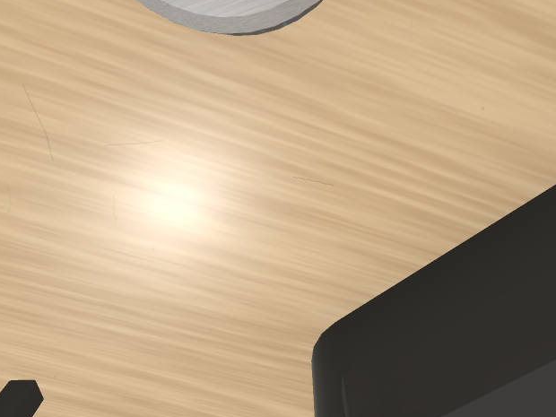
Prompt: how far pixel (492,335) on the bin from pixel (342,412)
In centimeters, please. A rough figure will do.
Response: Approximately 6 centimetres.

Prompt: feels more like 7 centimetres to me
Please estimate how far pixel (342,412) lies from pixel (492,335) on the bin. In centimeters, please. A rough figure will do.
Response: Approximately 6 centimetres.

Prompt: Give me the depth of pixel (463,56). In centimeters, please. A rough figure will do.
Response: Approximately 14 centimetres.

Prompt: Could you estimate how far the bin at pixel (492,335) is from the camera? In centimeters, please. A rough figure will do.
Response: Approximately 12 centimetres.

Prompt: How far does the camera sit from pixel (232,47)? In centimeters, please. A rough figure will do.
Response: Approximately 14 centimetres.

